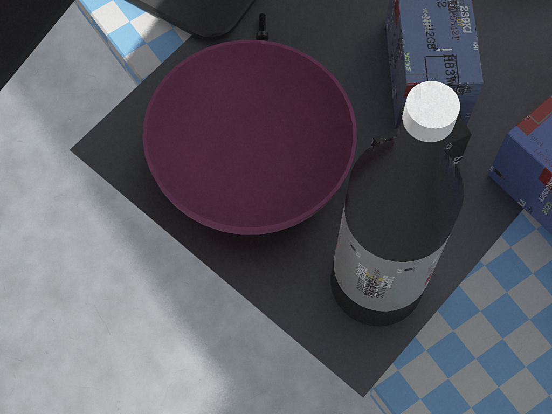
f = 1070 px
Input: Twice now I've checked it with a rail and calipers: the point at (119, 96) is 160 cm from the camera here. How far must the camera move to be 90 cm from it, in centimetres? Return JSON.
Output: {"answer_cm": 70}
